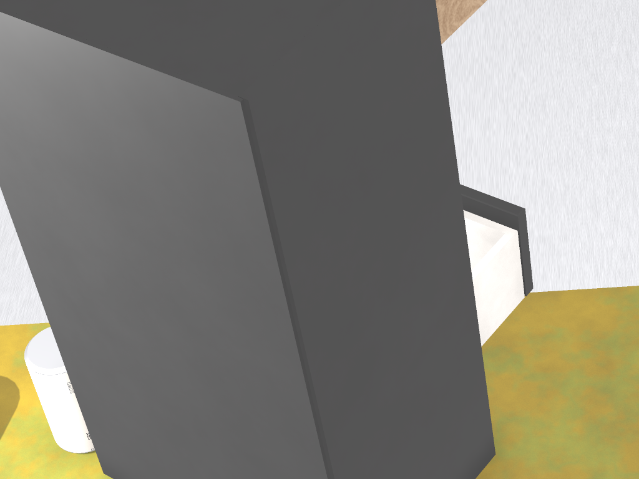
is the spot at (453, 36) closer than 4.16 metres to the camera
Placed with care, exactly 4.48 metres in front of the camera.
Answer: No
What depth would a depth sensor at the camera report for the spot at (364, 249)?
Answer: That's 1.81 metres.
